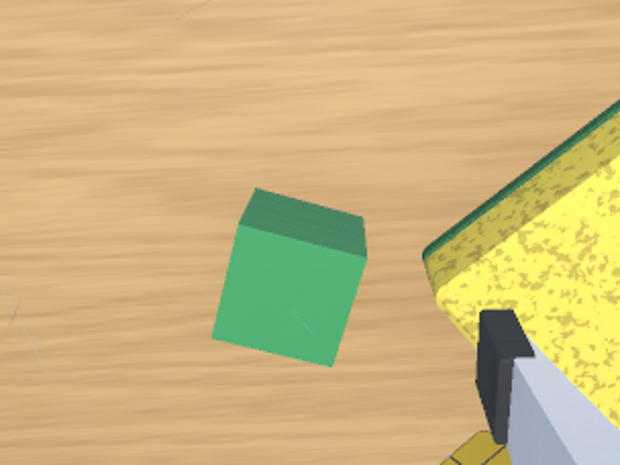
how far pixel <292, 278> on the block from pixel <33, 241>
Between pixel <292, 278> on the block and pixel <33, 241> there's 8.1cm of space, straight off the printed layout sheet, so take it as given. 8.1cm.
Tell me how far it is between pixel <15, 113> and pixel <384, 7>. About 9.9cm.
